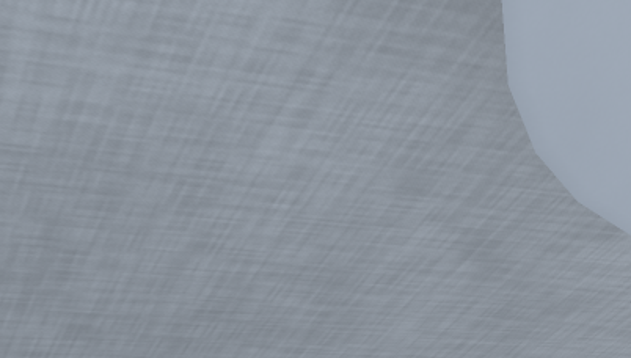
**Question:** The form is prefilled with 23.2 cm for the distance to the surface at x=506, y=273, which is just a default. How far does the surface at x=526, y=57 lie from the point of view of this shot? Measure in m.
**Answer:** 0.149

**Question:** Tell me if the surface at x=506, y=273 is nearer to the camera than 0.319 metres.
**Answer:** yes

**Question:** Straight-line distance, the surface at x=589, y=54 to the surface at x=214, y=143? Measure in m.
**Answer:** 0.069

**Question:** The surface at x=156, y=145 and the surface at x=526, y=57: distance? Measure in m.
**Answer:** 0.072

